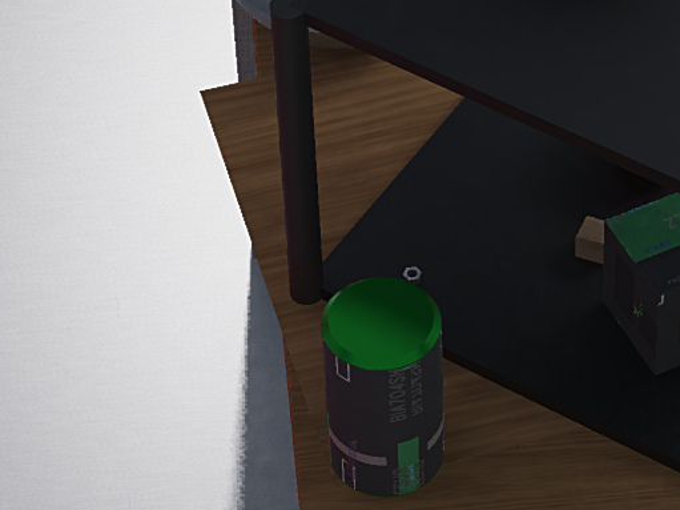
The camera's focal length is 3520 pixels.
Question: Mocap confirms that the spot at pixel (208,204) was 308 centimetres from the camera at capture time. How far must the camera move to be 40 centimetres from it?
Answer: 268 centimetres.

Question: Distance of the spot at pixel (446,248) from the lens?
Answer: 218 centimetres.

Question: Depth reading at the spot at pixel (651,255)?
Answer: 207 centimetres.

